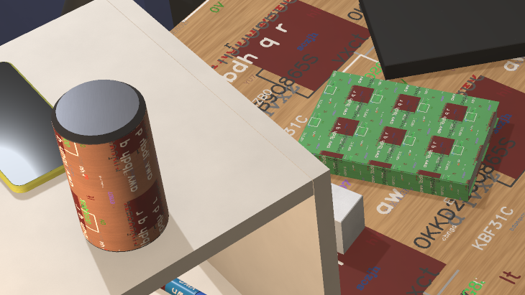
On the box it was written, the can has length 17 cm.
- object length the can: 17 cm
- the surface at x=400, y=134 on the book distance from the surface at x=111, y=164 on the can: 73.8 cm
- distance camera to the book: 200.8 cm
